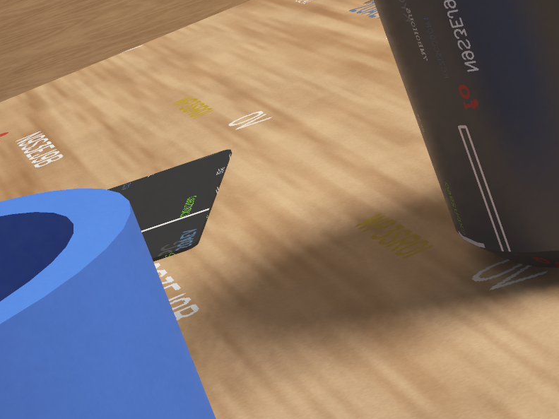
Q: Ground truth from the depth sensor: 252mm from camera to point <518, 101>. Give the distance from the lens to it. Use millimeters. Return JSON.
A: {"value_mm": 252}
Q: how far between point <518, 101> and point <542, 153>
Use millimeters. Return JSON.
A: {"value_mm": 7}
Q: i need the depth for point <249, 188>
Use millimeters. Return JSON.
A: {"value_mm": 366}
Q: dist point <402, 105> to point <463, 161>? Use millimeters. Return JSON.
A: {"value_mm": 121}
